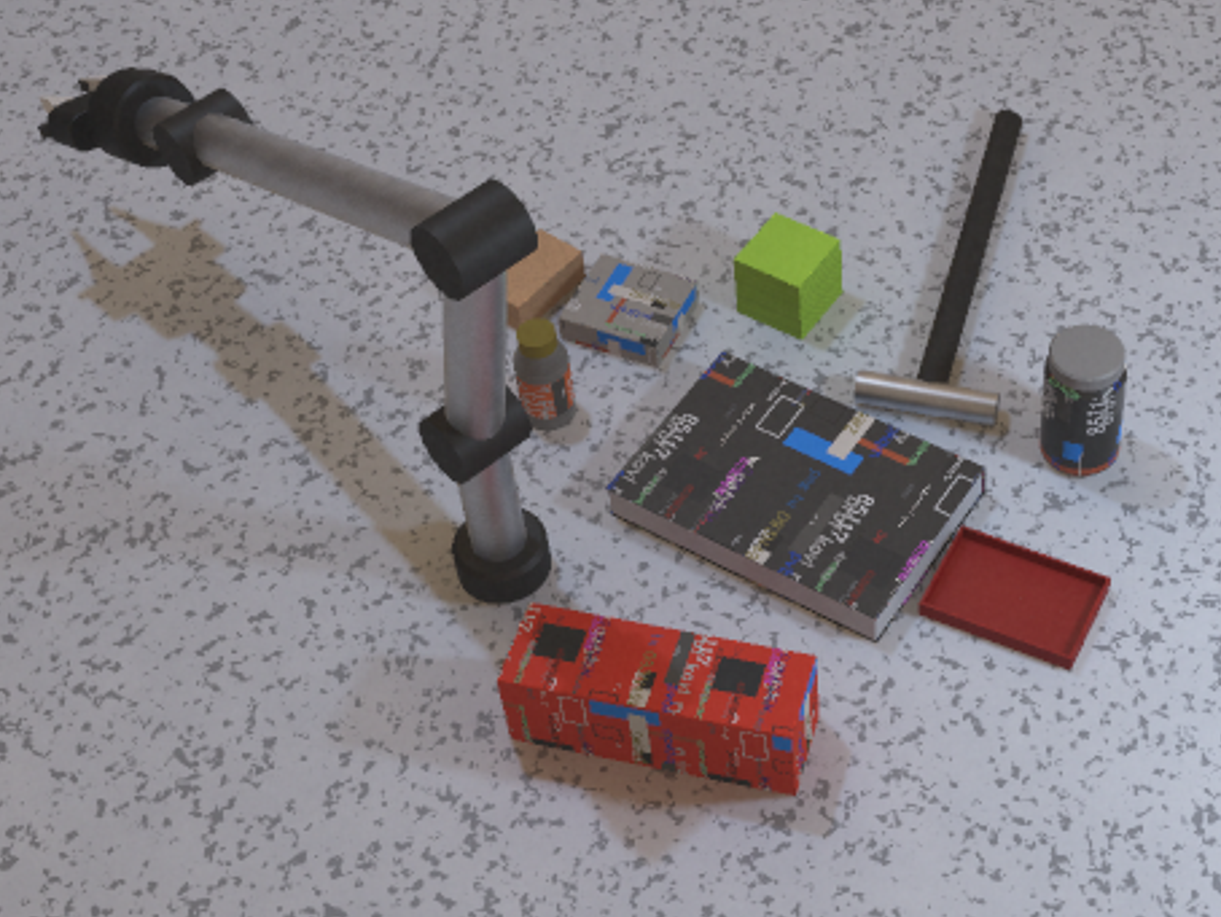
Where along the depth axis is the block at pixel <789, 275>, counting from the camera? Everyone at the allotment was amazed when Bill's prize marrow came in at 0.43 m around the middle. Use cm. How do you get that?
Physical size: about 9.2 cm
Opposite edges: (737, 253), (837, 297)
Apparent size = sqrt((837 - 737)^2 + (297 - 253)^2) = 109 px
Focal length: about 2290 px
Depth = focal length * physical size / apparent size = 2290 * 9.2 / 109 = 193.3 cm
